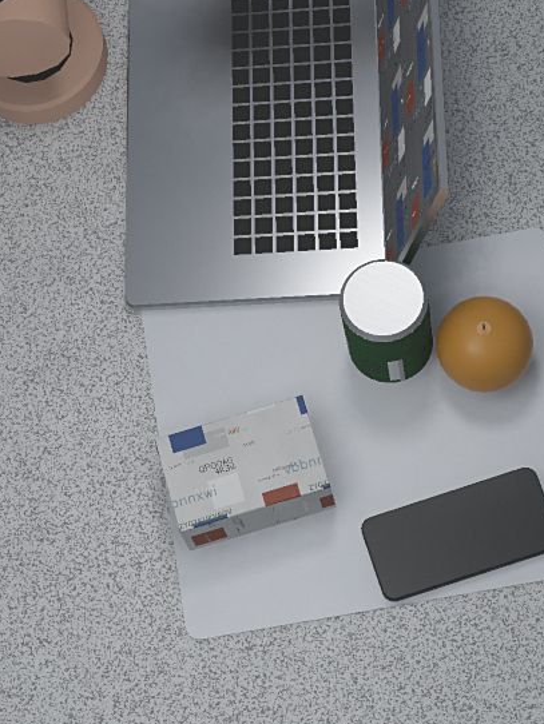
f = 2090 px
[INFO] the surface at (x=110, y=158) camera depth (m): 1.93
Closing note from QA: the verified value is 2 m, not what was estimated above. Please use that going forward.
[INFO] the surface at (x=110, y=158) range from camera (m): 2
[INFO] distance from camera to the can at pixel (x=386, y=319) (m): 1.79
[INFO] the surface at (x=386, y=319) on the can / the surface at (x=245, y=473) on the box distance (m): 0.18
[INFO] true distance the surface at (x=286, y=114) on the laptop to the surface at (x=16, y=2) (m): 0.28
